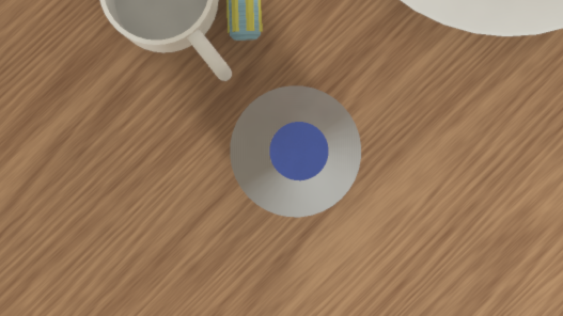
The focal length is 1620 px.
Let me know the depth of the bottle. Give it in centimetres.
82.1 centimetres.
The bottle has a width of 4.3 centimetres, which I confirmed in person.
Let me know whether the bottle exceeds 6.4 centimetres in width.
No.
